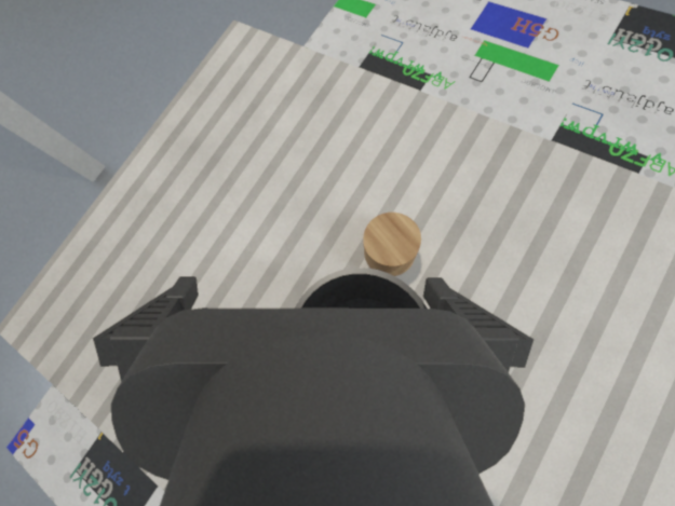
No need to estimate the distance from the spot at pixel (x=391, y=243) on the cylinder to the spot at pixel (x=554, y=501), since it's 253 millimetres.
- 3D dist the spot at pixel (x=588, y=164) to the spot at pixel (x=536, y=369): 218 millimetres.
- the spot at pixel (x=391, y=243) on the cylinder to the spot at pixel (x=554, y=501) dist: 253 millimetres.
